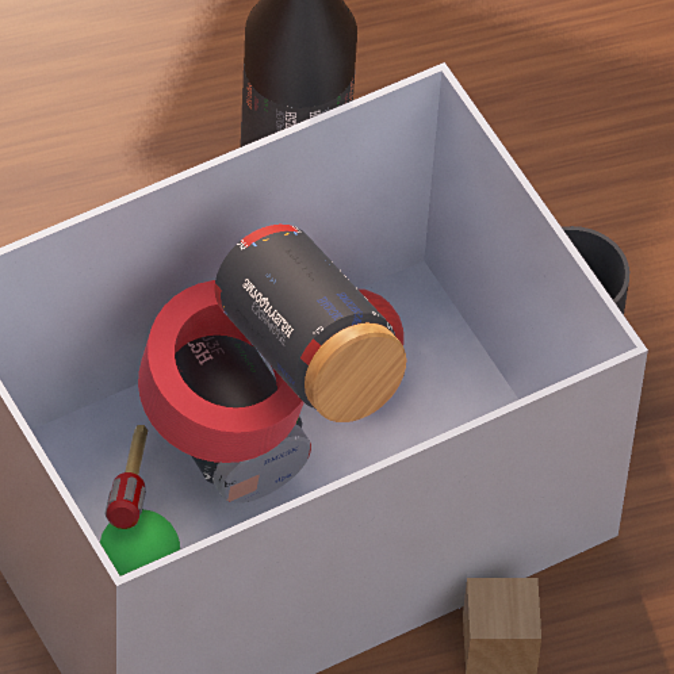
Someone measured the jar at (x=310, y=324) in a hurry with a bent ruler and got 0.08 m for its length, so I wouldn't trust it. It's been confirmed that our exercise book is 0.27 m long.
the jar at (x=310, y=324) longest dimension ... 0.14 m
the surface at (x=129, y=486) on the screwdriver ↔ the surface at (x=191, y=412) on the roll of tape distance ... 0.07 m
